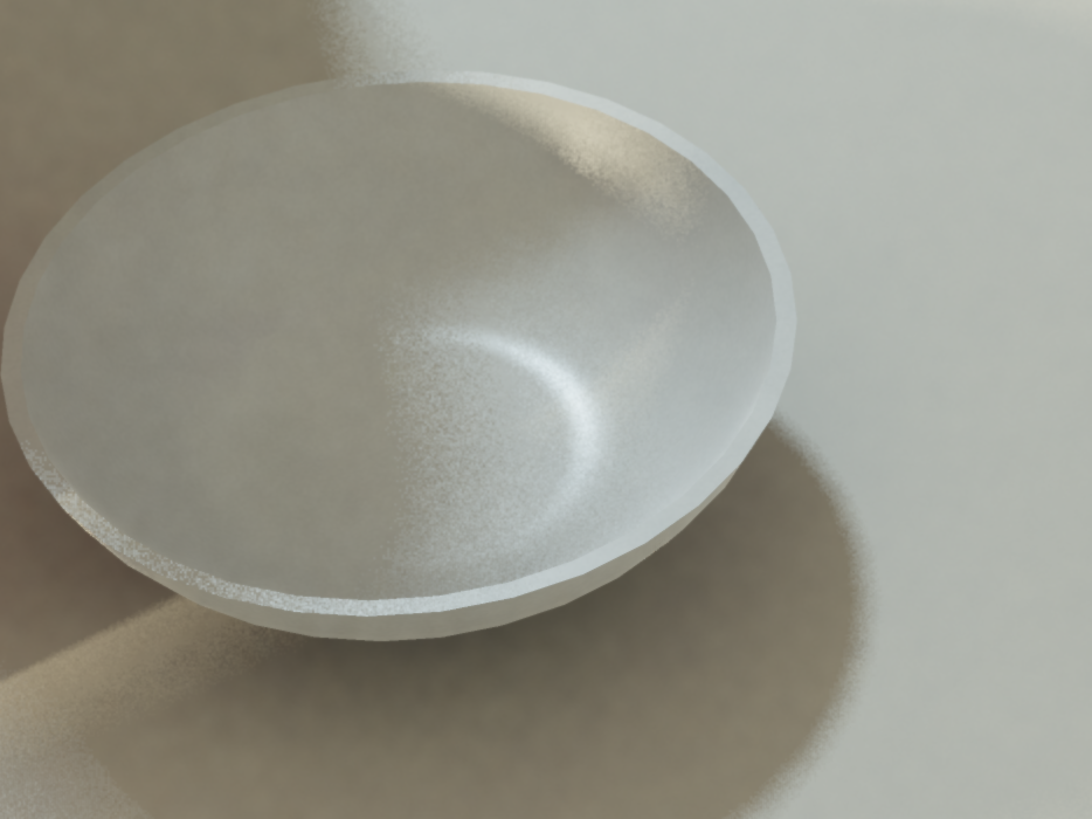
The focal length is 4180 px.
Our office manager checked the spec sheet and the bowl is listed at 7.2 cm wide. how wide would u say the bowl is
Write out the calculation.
Real size = 7.2 cm, as given
There's nothing to calculate: the width is 7.2 cm.
